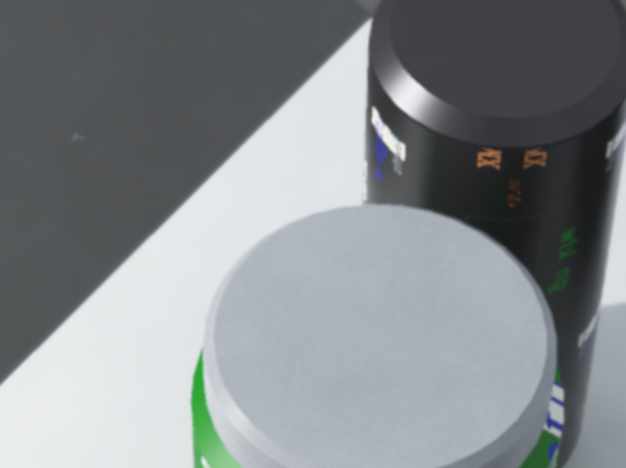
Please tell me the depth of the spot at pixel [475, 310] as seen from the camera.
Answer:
About 488 mm
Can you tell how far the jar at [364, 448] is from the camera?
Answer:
About 469 mm
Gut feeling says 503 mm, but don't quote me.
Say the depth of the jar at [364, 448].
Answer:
About 469 mm
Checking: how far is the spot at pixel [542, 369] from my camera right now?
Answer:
About 480 mm
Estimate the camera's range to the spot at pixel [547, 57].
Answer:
About 508 mm
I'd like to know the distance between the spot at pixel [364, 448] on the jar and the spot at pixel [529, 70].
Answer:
About 85 mm
